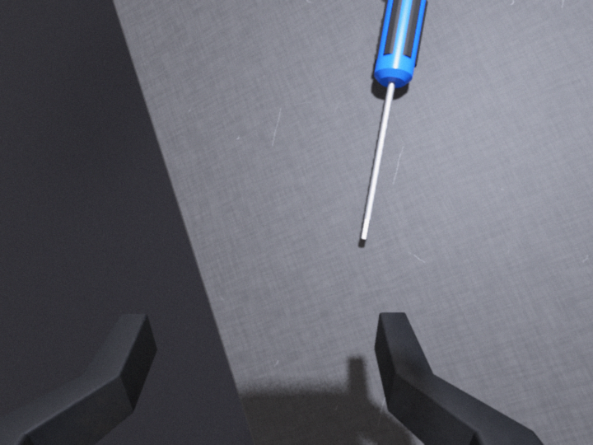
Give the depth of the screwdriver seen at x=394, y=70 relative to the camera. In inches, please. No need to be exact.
around 7 in
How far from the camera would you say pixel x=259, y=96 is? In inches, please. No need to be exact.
around 9 in
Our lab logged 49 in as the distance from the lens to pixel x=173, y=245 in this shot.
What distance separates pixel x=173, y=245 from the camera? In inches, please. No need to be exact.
49 in
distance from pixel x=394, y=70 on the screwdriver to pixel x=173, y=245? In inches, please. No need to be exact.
around 46 in
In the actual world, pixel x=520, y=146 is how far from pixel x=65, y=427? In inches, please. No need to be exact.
around 8 in
